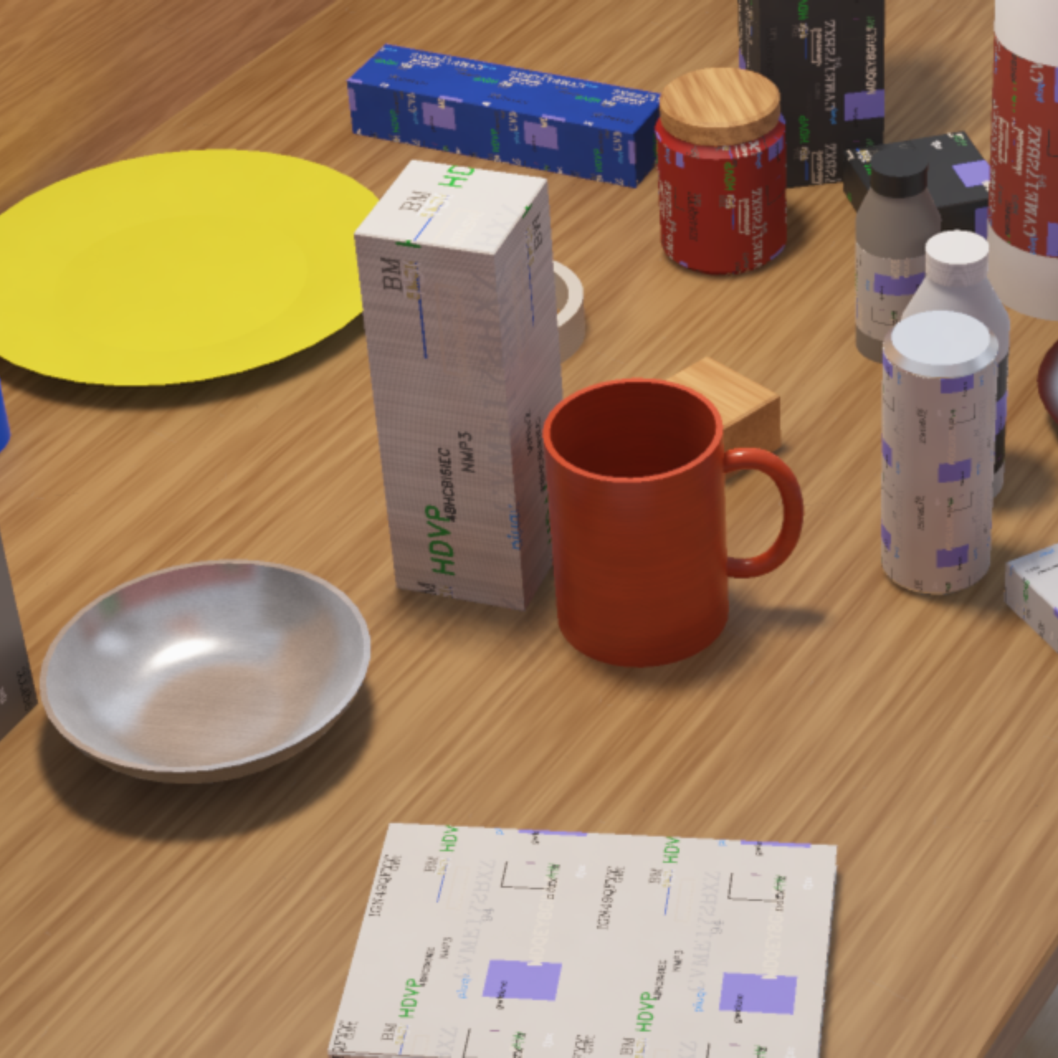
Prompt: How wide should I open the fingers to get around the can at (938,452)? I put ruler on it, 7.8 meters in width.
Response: About 0.05 meters, going by the photo. Is 7.8 meters a typo?

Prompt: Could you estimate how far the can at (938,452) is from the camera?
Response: Close to 1.33 meters.

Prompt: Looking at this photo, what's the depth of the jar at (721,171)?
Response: 1.58 meters.

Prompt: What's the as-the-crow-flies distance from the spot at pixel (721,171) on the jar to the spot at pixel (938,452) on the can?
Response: 0.31 meters

